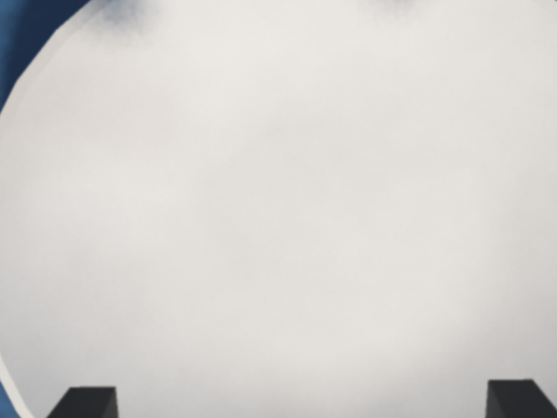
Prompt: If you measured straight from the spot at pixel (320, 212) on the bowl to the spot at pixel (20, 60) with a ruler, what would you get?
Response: Around 97 mm.

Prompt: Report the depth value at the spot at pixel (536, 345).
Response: Around 208 mm.

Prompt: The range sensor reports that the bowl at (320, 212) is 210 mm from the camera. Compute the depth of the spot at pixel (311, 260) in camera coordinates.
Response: Around 215 mm.

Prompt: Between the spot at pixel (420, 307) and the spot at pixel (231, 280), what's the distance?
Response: Around 59 mm.

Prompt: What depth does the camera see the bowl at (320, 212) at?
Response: 210 mm.

